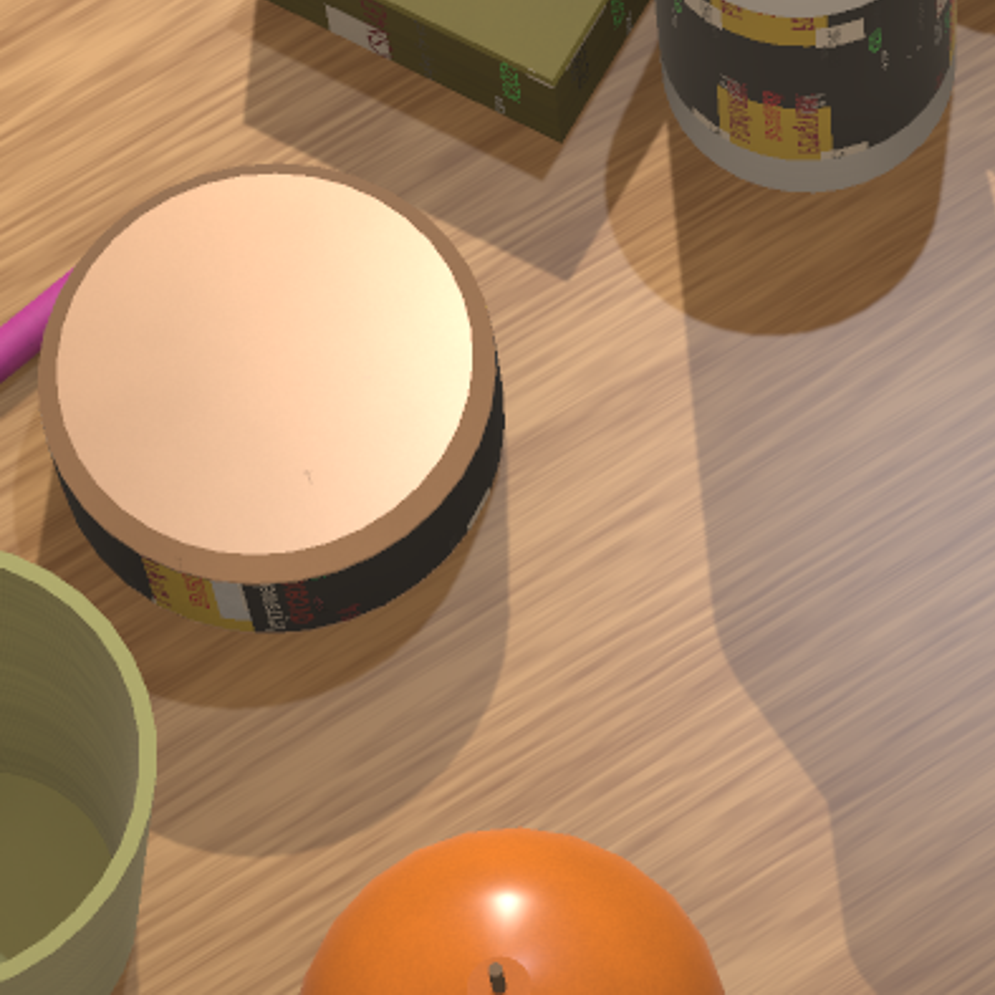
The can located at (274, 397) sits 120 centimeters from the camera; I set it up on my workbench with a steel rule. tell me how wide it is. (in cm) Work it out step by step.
Depth ≈ 120.0 cm (your figure)
Edges: (52, 454), (493, 343)
Apparent span = √((493 − 52)² + (454 − 343)²) = 455 px
Focal length ≈ 6330 px
Physical span = depth × apparent span / focal length = 120.0 × 455 / 6330 = 8.6 cm
